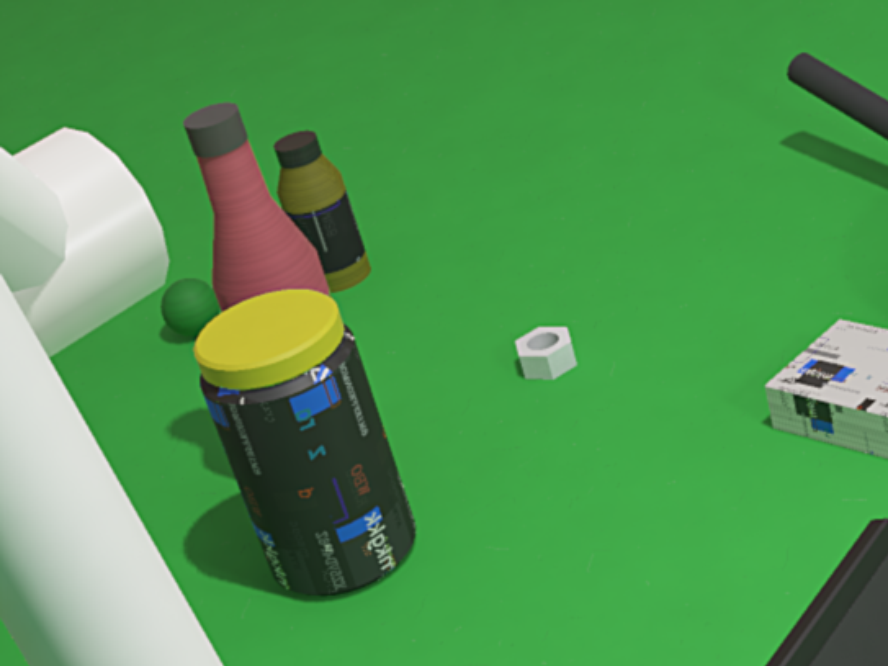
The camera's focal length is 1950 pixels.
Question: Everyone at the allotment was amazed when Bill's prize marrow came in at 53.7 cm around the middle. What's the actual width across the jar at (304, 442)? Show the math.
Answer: Distance ≈ 100.3 cm
Edges: (230, 468), (379, 419)
Size in pixels = √((379 − 230)² + (468 − 419)²) = 157 px
Physical size = distance × size in pixels / focal length = 100.3 × 157 / 1950 = 8.1 cm
